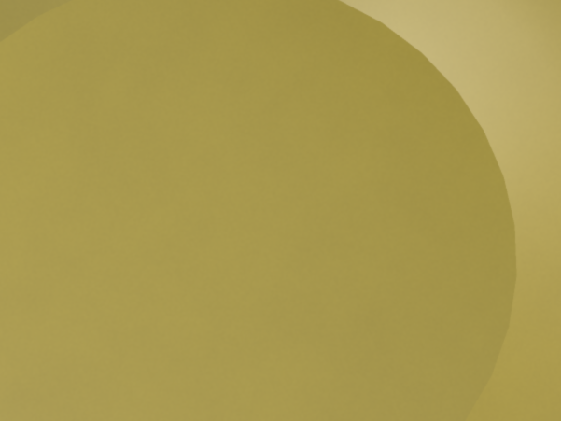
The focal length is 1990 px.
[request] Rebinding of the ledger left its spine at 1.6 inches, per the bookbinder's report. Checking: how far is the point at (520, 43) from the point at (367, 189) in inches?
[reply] 1.7 inches
